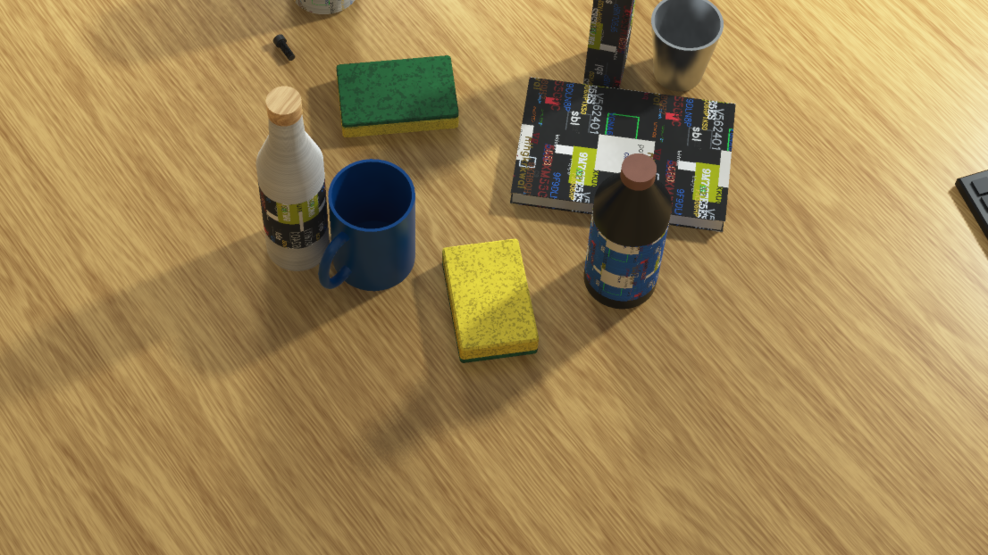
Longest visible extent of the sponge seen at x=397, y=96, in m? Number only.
0.11
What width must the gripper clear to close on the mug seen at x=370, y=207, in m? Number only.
0.08
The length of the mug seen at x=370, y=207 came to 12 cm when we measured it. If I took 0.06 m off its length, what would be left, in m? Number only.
0.06
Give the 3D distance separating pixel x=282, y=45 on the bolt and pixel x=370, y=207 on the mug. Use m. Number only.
0.22
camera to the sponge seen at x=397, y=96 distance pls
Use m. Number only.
1.8
